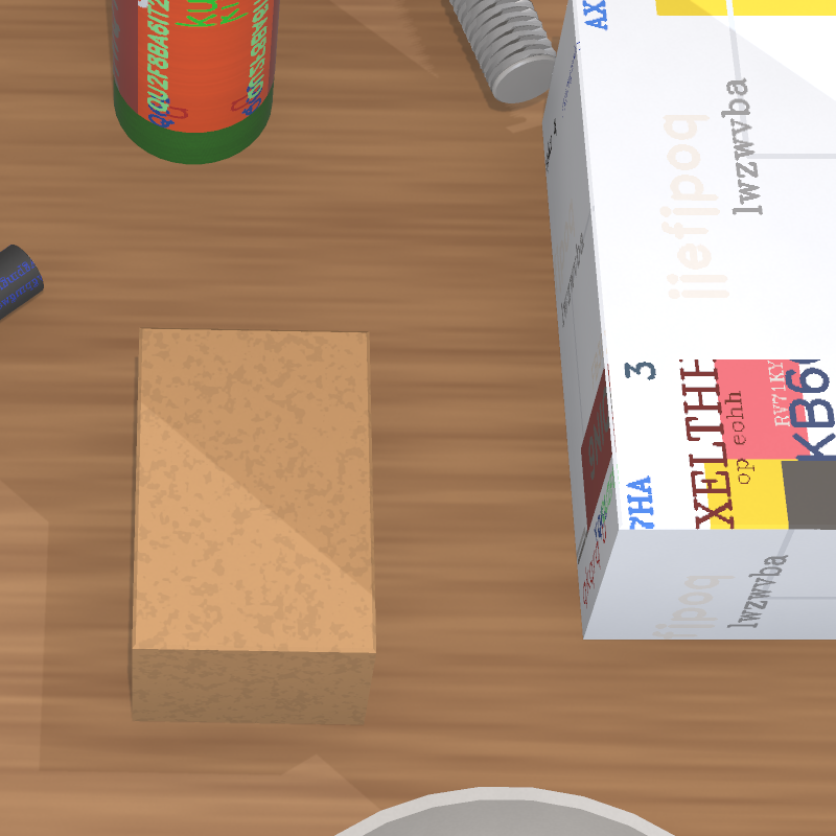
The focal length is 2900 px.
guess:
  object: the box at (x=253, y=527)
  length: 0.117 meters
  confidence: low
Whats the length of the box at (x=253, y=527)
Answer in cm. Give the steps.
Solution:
Depth ≈ 69.0 cm
Edges: (252, 722), (259, 329)
Size in the image = √((259 − 252)² + (722 − 329)²) = 393 px
Actual size = depth × size in the image ÷ focal length = 69.0 × 393 ÷ 2900 = 9.4 cm
